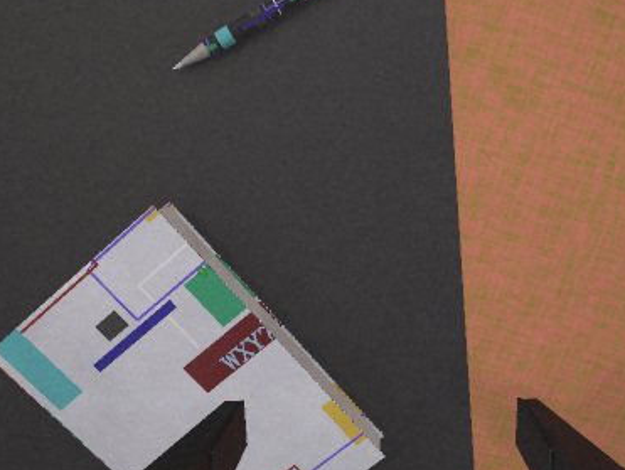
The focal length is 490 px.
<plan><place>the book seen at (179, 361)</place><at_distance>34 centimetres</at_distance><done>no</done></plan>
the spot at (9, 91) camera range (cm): 26.5
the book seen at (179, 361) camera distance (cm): 25.5
